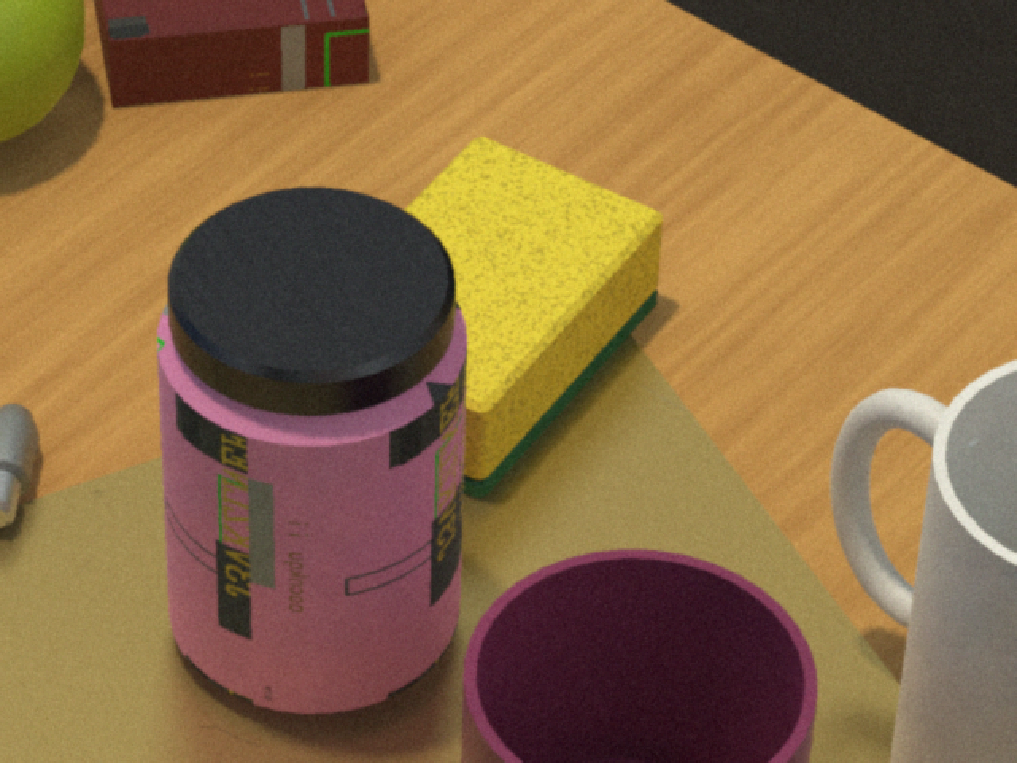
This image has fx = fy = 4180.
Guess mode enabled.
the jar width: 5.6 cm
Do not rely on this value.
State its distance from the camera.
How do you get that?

True span ~ 7.4 cm
Opposite edges: (162, 450), (463, 450)
Apparent span = 463 - 162 = 301 px
Distance = focal length * true span / apparent span = 4180 * 7.4 / 301 = 102.8 cm
